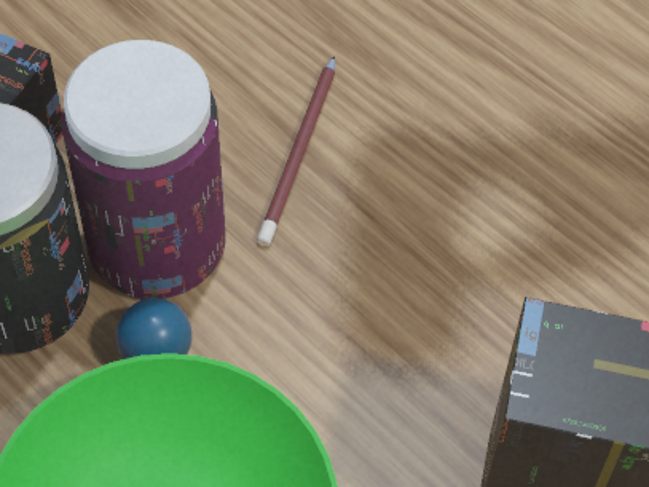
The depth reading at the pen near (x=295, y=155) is 94.1 cm.
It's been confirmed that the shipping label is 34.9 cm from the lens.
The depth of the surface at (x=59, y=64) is 98.6 cm.
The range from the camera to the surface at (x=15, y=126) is 79.1 cm.
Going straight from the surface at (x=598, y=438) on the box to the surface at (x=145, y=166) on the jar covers 26.6 cm.
